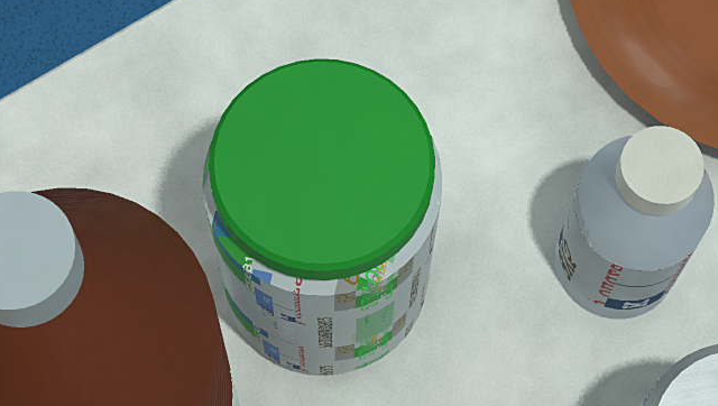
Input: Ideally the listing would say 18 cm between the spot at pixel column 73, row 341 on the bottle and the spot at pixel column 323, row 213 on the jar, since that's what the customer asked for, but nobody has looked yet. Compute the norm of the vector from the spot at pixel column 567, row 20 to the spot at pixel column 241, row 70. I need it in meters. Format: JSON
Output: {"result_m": 0.145}
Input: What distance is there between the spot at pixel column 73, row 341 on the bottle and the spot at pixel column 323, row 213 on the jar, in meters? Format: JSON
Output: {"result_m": 0.173}
